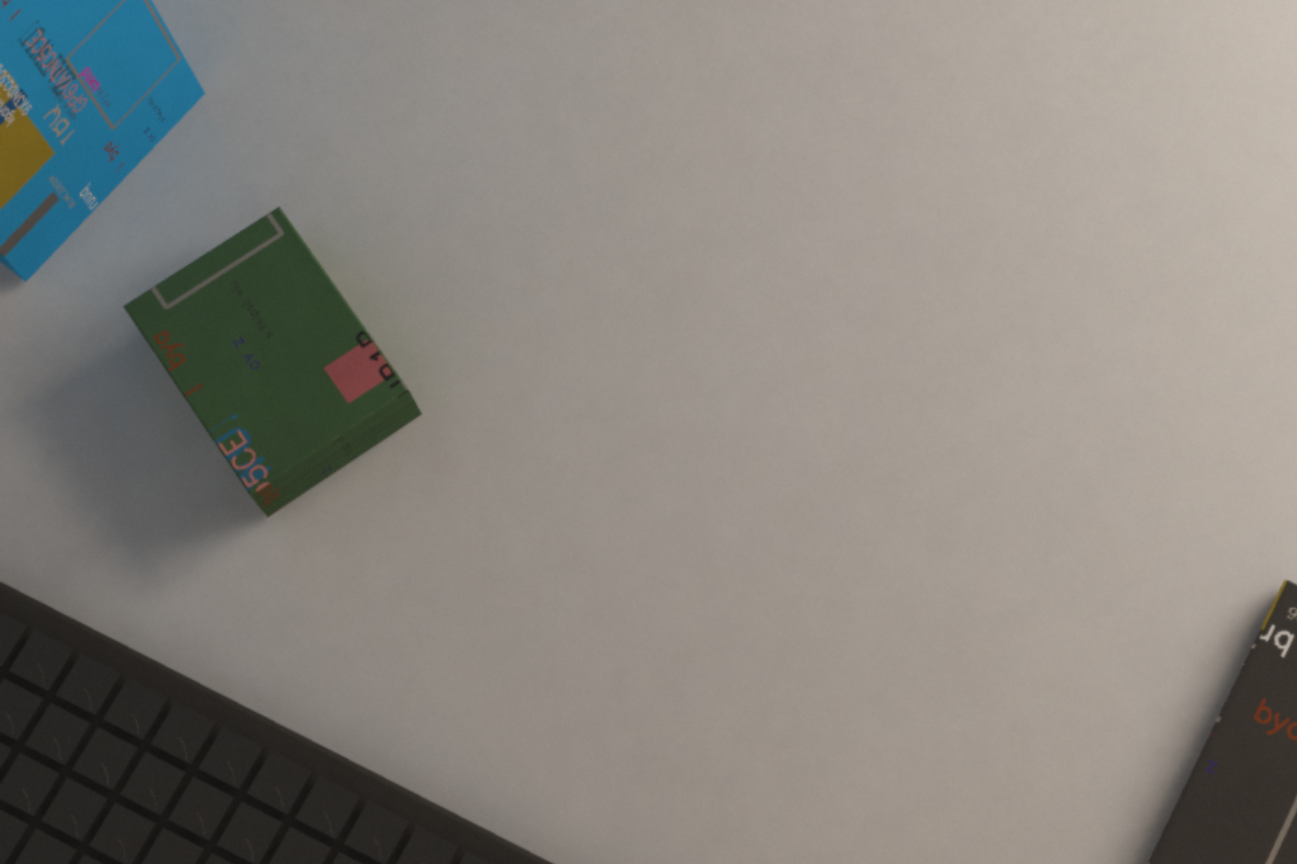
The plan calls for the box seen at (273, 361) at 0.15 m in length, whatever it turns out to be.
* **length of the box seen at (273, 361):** 0.092 m.
